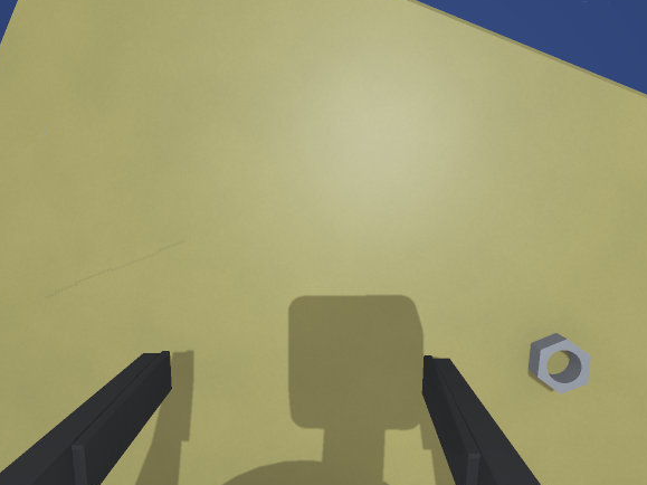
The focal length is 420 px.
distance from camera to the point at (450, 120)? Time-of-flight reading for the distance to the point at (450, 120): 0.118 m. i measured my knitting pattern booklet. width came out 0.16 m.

It's 0.118 m.

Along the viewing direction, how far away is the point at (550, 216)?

Depth: 0.116 m.

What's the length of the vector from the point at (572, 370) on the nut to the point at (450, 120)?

I get 0.077 m.

